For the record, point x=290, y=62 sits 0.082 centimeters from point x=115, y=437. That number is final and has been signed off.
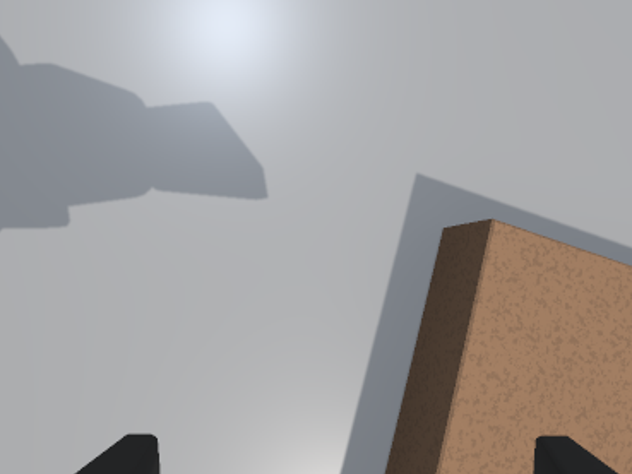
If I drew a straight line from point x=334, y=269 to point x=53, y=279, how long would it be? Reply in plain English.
Looks like 8.7 centimeters.
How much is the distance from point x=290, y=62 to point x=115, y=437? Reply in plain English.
0.082 centimeters can't be right. It looks like about 13.2 centimeters.
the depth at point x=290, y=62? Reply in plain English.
Looks like 19.9 centimeters.
